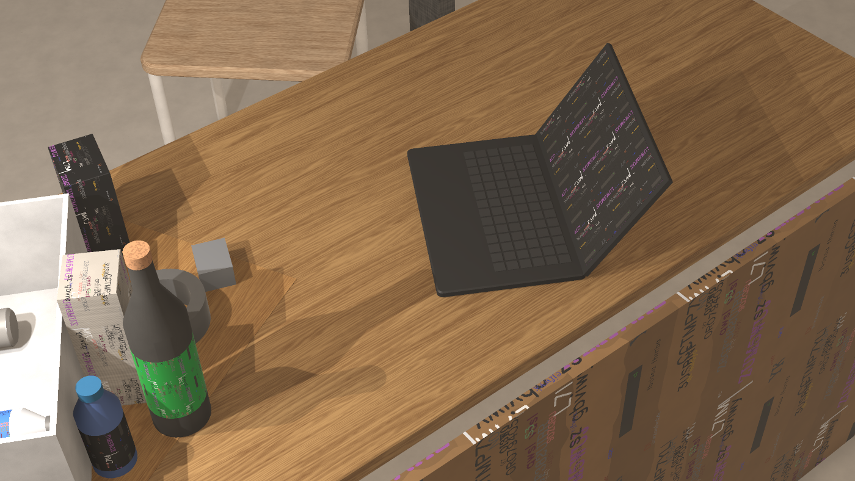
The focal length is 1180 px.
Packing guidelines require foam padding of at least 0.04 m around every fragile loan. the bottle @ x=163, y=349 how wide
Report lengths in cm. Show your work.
Distance from the camera ≈ 139.4 cm
Opposite edges: (129, 346), (192, 330)
Span in pixels = sqrt((192 - 129)^2 + (346 - 330)^2) = 65 px
True span = distance from the camera * span in pixels / focal length = 139.4 * 65 / 1180 = 7.7 cm
